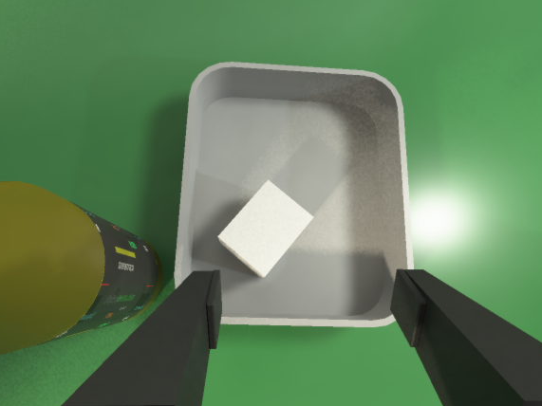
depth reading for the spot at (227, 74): 244 millimetres
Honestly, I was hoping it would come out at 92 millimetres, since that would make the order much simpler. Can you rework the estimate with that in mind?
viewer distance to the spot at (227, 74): 244 millimetres
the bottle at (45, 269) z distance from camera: 106 millimetres
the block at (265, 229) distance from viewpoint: 214 millimetres
